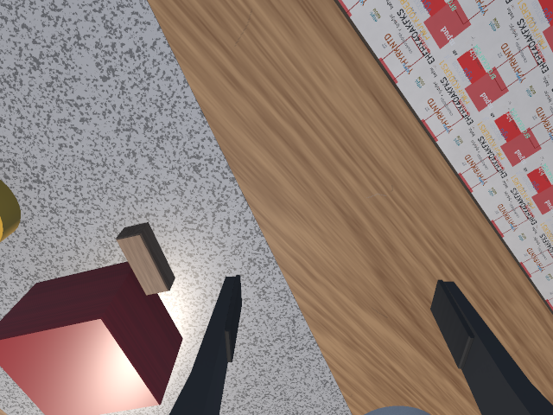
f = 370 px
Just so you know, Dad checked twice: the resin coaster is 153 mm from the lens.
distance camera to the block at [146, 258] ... 263 mm
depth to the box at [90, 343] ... 239 mm
